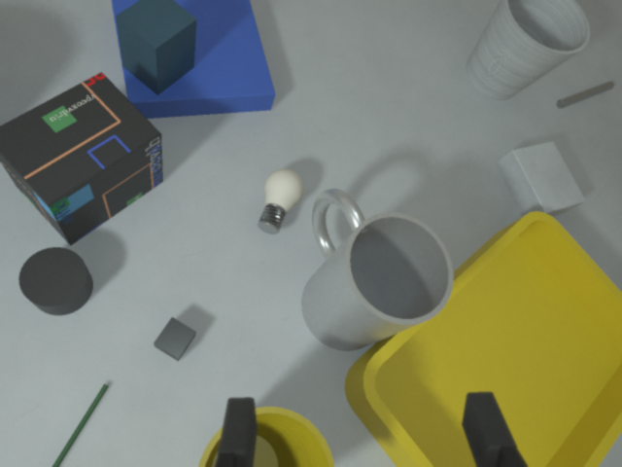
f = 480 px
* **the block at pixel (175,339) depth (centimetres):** 30.4
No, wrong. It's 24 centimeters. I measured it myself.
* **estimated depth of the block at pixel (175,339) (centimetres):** 24
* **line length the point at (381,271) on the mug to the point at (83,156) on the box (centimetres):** 16.4
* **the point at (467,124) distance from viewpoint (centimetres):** 36
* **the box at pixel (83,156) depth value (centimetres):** 22
